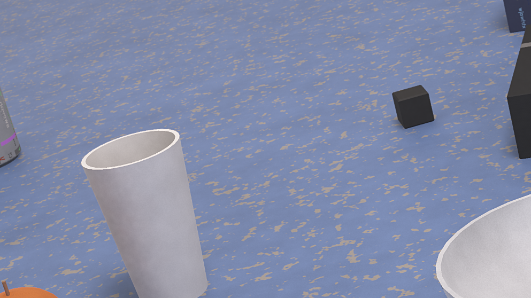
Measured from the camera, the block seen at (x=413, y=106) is 117.8 cm away.
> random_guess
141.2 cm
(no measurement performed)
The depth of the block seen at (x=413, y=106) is 117.8 cm.
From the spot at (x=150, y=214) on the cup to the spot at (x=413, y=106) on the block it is 33.8 cm.
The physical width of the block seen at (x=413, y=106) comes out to 3.1 cm.
